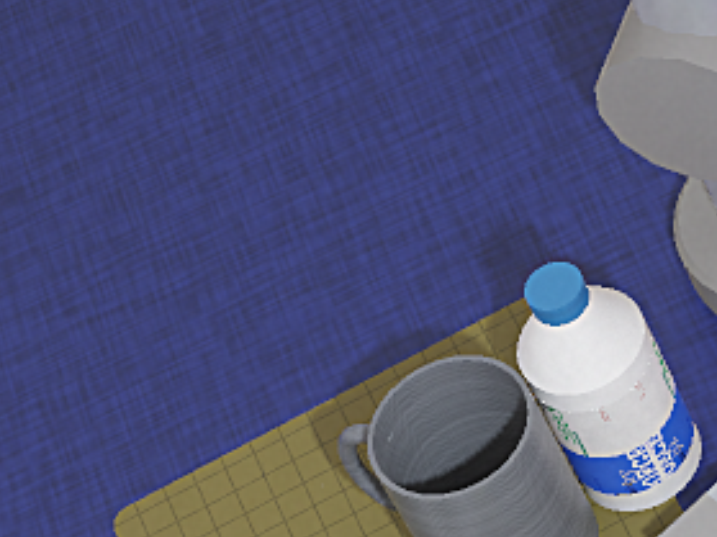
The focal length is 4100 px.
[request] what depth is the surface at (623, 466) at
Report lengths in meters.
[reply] About 2.08 meters
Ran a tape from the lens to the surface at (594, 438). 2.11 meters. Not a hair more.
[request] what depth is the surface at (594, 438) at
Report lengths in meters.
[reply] 2.11 meters
